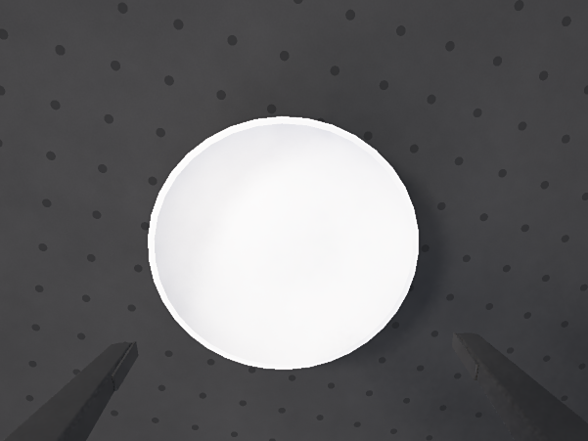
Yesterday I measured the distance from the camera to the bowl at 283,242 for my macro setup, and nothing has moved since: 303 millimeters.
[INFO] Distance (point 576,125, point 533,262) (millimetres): 111
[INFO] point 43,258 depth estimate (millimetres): 307
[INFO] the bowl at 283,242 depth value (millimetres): 303
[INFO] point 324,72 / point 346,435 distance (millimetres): 323
